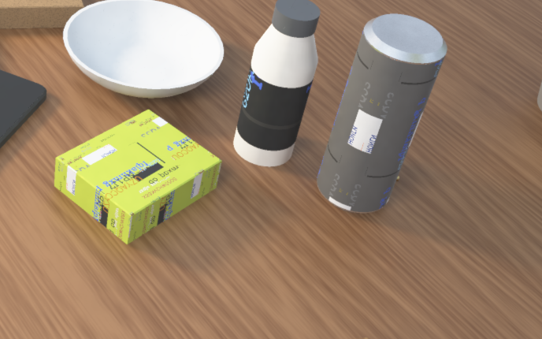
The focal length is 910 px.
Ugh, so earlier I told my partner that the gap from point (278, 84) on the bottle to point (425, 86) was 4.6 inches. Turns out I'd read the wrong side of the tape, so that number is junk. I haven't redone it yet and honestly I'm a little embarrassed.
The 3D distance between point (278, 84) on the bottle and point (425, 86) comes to 3.9 inches.
